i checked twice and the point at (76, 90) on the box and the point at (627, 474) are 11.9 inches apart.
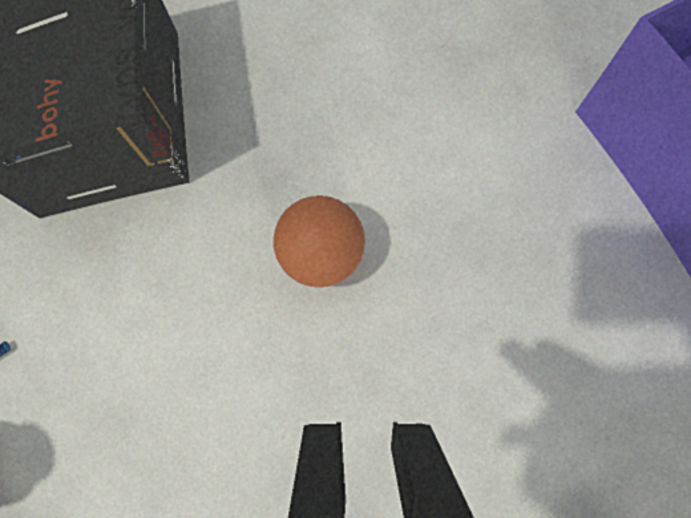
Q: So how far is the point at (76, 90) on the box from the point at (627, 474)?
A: 11.9 inches
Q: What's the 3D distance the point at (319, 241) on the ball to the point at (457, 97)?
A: about 4.7 inches
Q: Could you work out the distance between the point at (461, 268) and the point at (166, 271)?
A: about 5.5 inches
